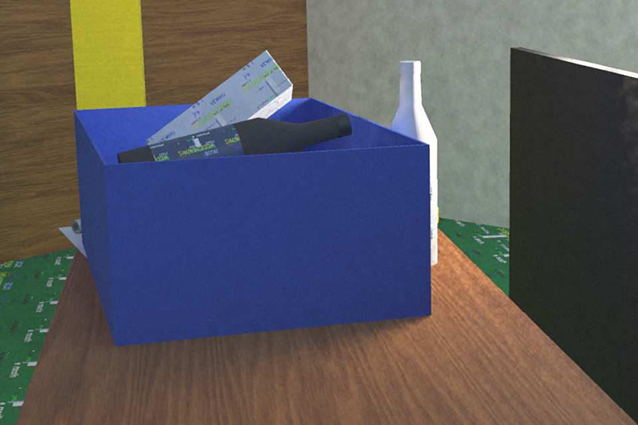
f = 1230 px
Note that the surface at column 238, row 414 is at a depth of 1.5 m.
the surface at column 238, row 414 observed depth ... 1.5 m.
